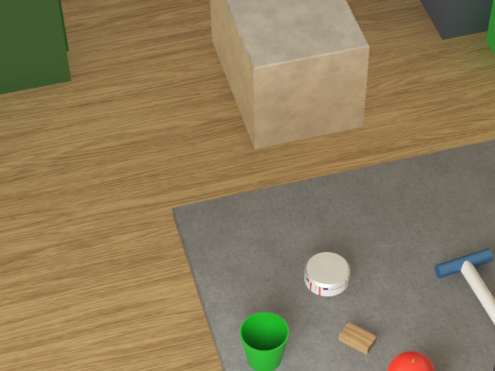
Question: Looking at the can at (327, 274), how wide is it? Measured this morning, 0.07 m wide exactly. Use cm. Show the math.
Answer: Real size ≈ 7.0 cm (as stated)
No estimate is needed, so the answer is 7.0 cm.
